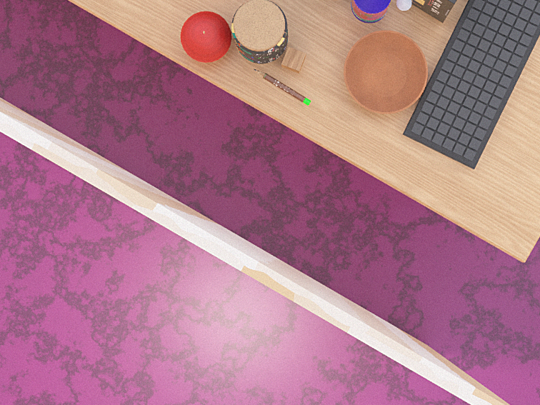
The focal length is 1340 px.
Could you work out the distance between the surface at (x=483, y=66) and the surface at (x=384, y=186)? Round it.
0.8 m
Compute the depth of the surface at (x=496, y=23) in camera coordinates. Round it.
2.2 m
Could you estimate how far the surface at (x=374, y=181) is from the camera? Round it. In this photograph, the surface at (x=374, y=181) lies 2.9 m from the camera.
2.9 m
